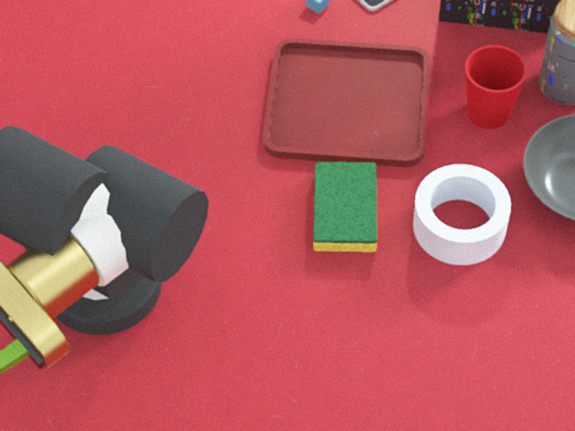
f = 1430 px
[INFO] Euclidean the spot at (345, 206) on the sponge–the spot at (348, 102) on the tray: 17 centimeters.
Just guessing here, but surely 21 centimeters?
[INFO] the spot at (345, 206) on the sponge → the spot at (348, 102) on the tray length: 17 centimeters.
